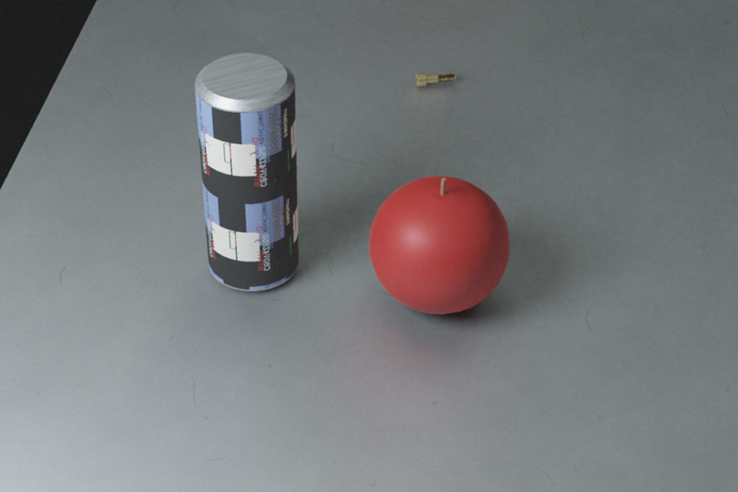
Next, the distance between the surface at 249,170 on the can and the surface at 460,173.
0.196m

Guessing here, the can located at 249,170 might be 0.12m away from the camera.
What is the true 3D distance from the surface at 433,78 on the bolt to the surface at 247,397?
0.319m

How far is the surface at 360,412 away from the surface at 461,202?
0.127m

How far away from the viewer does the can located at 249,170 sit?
0.743m

